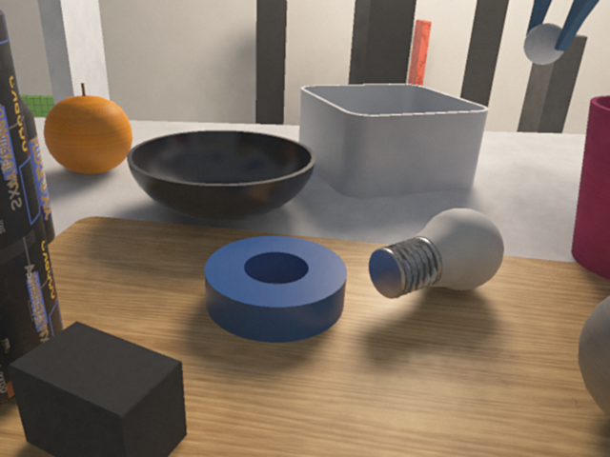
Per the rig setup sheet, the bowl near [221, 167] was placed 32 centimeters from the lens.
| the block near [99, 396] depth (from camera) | 11.8 centimeters |
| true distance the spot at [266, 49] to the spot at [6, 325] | 222.1 centimeters |
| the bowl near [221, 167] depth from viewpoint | 32 centimeters |
